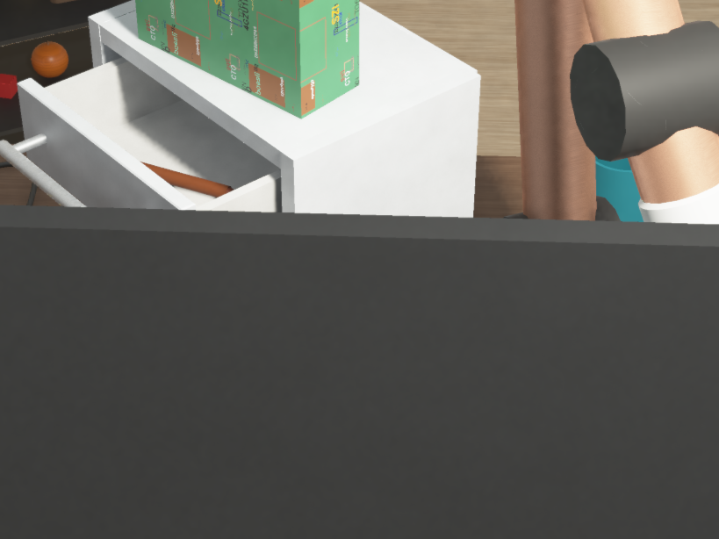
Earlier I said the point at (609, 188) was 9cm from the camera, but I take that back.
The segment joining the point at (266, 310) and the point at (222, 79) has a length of 34cm.
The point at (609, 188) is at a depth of 165cm.
